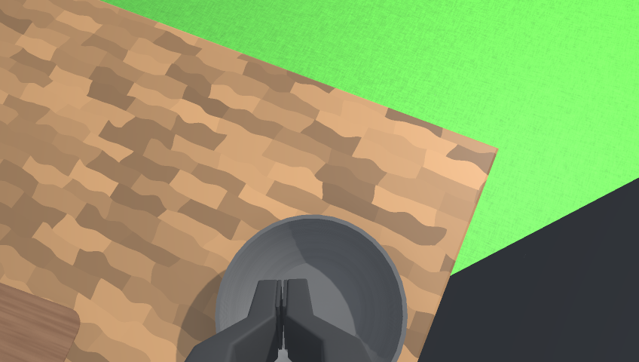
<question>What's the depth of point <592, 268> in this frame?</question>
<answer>Close to 30.1 cm.</answer>
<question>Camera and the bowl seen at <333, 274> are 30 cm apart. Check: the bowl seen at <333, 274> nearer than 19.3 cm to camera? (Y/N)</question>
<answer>N</answer>
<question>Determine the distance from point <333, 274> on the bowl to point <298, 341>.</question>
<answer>I get 16.5 cm.</answer>
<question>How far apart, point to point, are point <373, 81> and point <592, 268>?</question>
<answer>114.9 cm</answer>
